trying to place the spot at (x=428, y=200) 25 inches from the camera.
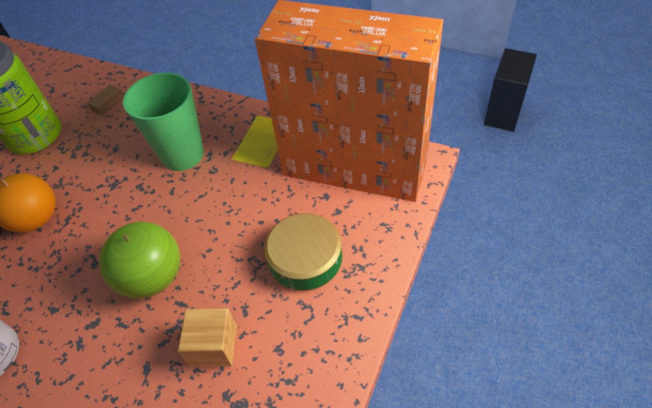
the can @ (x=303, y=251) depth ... 23 inches
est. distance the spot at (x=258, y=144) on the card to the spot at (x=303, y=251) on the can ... 8 inches
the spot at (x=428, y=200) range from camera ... 26 inches
